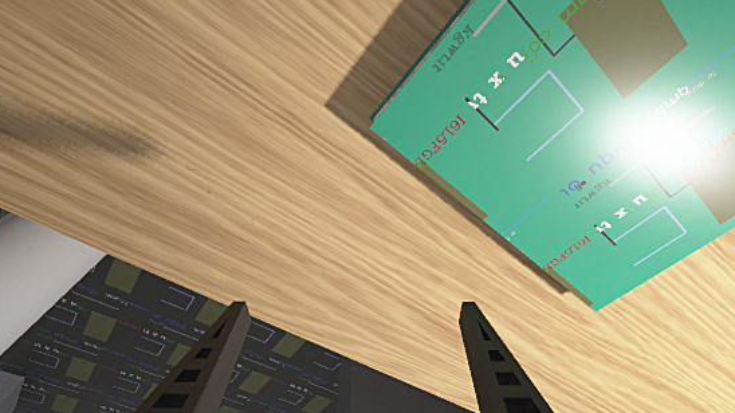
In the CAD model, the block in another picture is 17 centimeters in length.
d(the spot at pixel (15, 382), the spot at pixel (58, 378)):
16.6 centimeters
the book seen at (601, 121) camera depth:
16.6 centimeters
